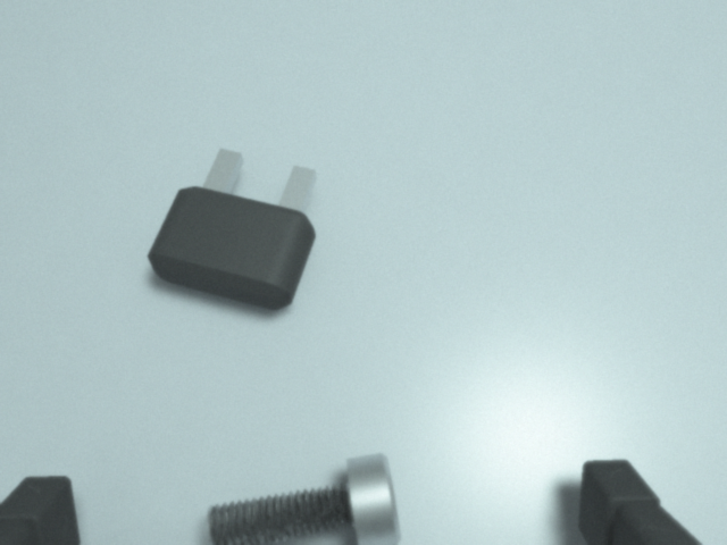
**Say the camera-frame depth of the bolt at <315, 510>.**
127 mm.

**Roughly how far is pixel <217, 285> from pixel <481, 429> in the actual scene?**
74 mm.

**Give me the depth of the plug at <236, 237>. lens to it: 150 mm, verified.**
150 mm.

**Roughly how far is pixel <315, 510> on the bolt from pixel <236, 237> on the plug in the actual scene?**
66 mm.

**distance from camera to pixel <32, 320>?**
159 mm.

